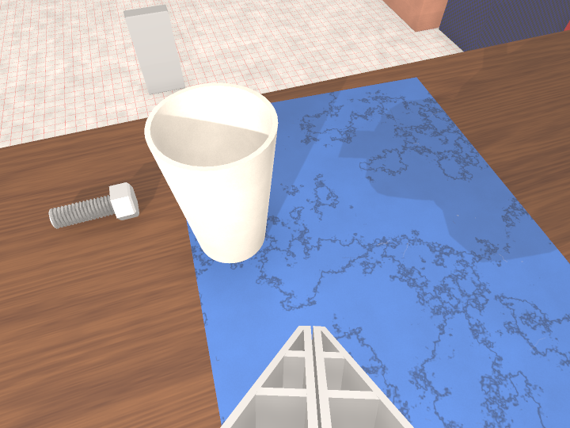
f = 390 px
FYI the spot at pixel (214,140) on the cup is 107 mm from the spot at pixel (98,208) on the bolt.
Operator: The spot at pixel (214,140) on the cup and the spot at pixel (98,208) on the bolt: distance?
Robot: 107 mm
